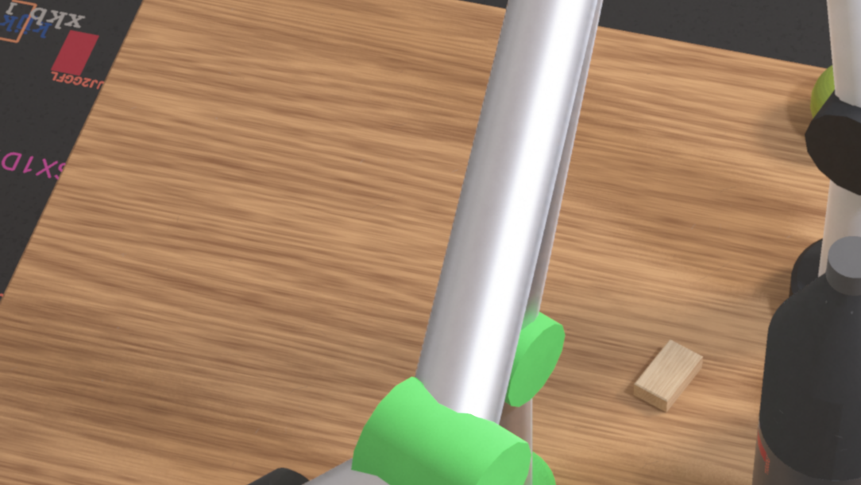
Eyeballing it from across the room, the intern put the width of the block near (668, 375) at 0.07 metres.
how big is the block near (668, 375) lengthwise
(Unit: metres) Looks like 0.05 metres.
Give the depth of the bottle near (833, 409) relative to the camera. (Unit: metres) It's 1.63 metres away.
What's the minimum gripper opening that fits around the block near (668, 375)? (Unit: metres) roughly 0.03 metres
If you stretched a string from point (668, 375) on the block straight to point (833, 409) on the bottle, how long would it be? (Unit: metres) ~0.29 metres
